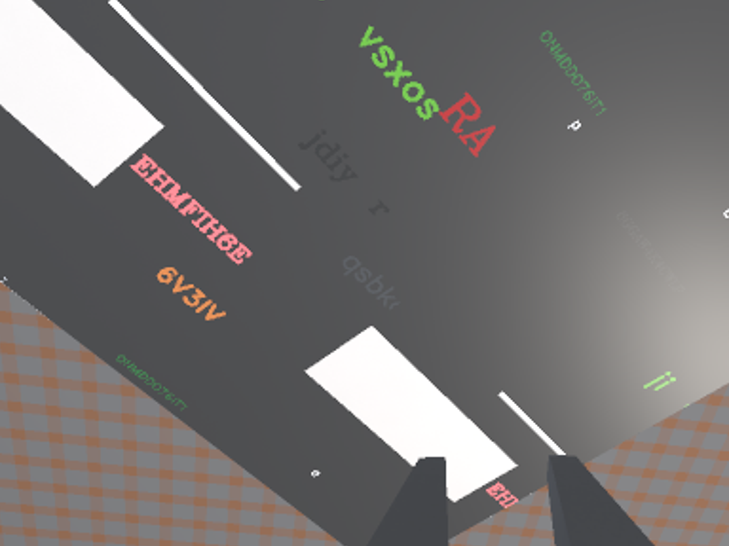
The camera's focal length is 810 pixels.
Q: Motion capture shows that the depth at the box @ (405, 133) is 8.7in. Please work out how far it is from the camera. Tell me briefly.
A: The camera is 8.7in from the box @ (405, 133).
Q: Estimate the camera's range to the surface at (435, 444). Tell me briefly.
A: Depth: 11.1in.
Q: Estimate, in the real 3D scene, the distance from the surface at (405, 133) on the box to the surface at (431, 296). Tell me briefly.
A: I get 2.1in.
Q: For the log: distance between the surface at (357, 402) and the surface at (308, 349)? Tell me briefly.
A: Straight line: 1.1in.
